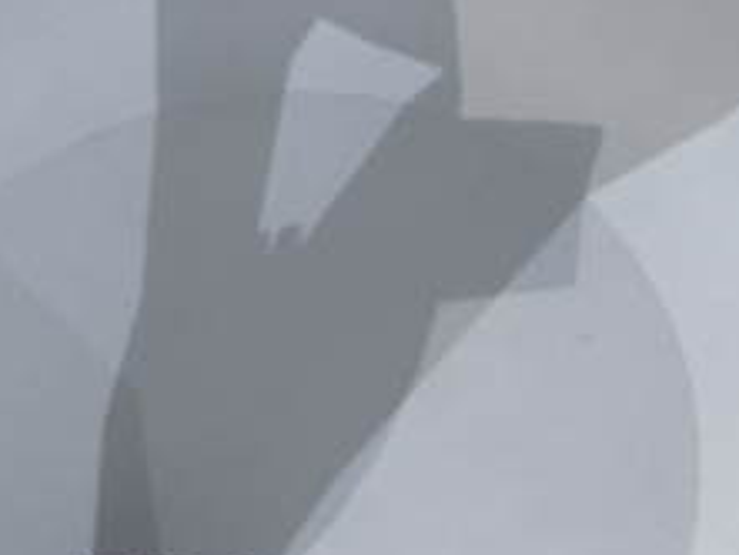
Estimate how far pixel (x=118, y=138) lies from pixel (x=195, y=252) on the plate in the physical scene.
The segment joining pixel (x=195, y=252) on the plate and pixel (x=118, y=138) has a length of 1.3 centimeters.
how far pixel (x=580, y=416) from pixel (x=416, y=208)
A straight line from pixel (x=580, y=416) to pixel (x=416, y=208) would be 3 centimeters long.
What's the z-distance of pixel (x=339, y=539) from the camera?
In camera coordinates, pixel (x=339, y=539) has a depth of 11.8 centimeters.
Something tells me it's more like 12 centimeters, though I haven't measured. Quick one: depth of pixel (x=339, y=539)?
Relative to the camera, pixel (x=339, y=539) sits at a depth of 11.8 centimeters.
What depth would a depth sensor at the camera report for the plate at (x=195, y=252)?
Seen from the camera, the plate at (x=195, y=252) lies at a depth of 10.2 centimeters.
